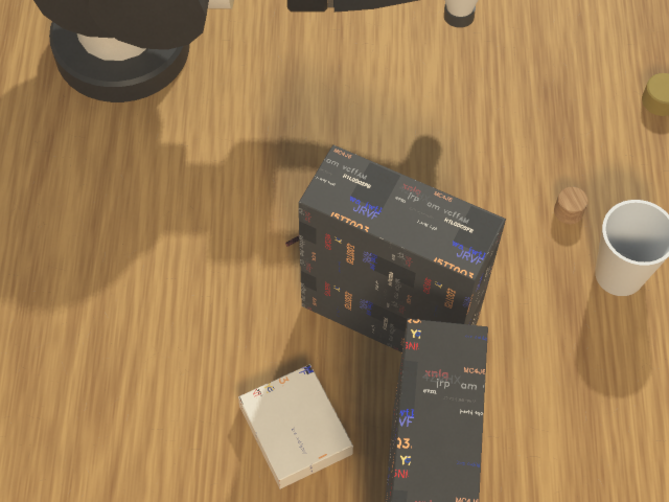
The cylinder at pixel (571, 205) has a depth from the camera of 117 centimetres.
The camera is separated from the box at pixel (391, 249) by 96 centimetres.
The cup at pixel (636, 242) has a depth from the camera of 115 centimetres.
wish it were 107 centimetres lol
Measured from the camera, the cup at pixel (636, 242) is 115 centimetres away.
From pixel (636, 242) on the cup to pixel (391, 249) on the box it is 30 centimetres.
